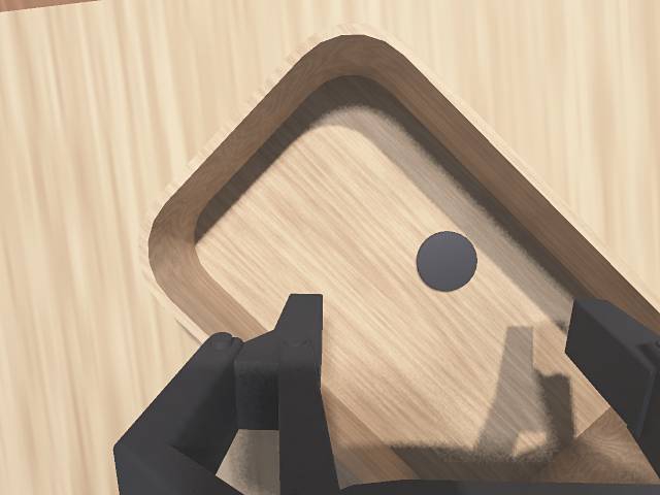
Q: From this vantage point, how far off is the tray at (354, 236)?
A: 17.1 cm.
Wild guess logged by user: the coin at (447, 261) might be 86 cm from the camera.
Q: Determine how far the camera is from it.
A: 16.9 cm.
